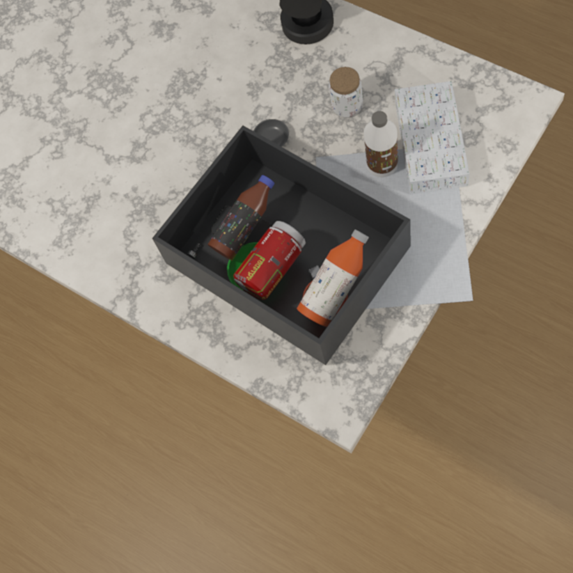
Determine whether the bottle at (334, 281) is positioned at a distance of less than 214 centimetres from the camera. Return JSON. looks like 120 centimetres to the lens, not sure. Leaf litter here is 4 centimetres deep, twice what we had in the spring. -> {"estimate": true}
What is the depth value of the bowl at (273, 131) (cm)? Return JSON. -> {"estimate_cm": 213}
